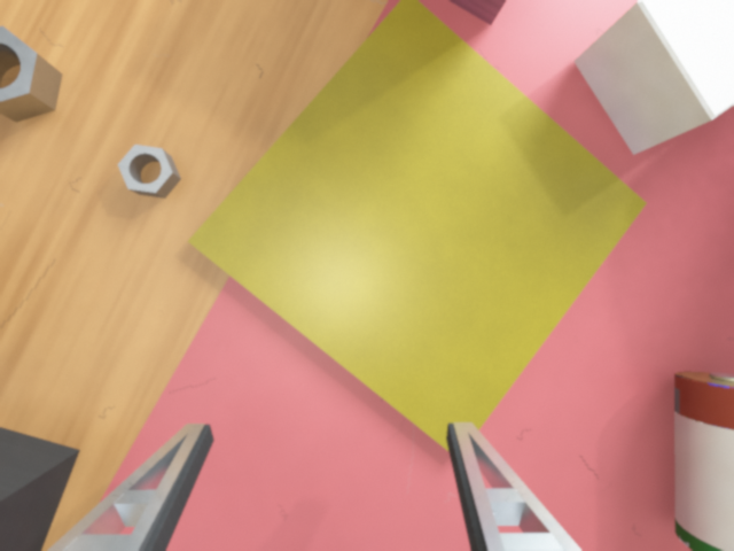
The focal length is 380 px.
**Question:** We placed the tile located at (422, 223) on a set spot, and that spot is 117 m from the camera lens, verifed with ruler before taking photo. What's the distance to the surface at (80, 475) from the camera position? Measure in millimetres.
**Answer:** About 108 millimeters.

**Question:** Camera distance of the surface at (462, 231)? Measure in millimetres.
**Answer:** Somewhere near 119 millimeters.

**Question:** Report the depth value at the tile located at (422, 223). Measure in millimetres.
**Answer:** That 117 m doesn't fit this picture. I'd estimate 117 millimeters.

